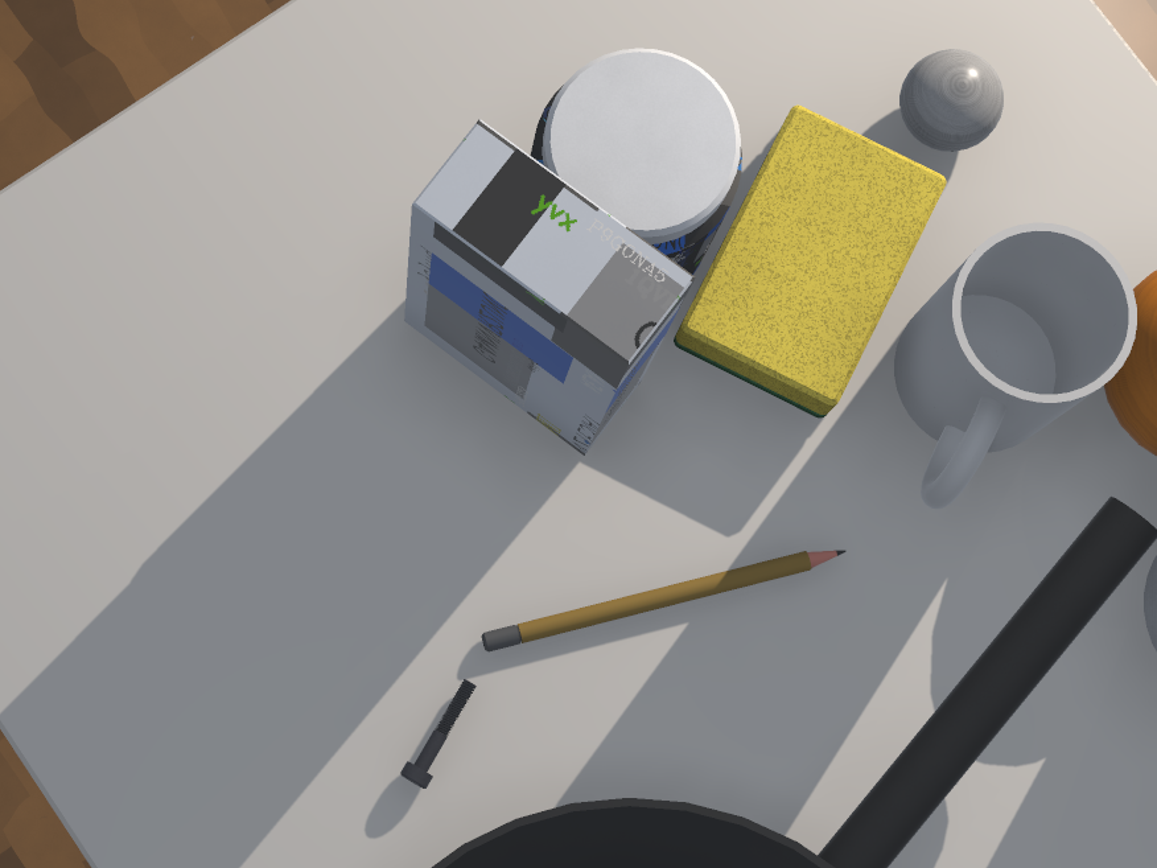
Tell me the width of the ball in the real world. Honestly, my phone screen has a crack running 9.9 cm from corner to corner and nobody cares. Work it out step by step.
Distance from the camera ≈ 99.8 cm
Opposite edges: (900, 100), (1003, 100)
Apparent span = 1003 − 900 = 103 px
Focal length ≈ 2580 px
Physical span = distance from the camera × apparent span / focal length = 99.8 × 103 / 2580 = 4.0 cm
